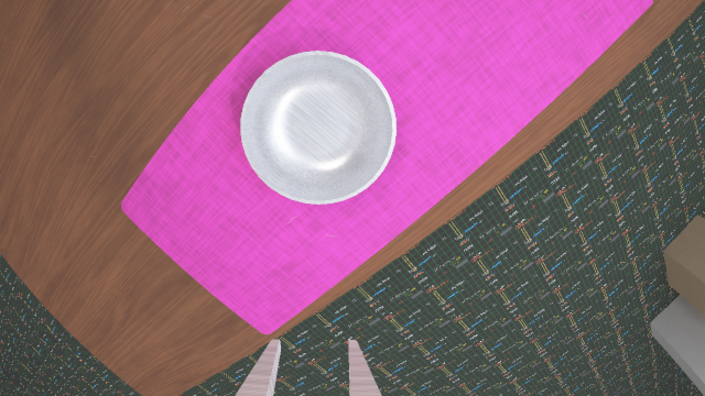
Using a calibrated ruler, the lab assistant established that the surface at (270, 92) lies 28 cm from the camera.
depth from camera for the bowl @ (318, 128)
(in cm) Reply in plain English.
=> The depth is 30.3 cm.
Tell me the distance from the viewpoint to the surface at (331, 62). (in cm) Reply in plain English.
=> 26.6 cm.
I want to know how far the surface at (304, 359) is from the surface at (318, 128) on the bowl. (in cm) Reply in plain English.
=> I get 119 cm.
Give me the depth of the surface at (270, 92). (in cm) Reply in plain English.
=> It's 28 cm away.
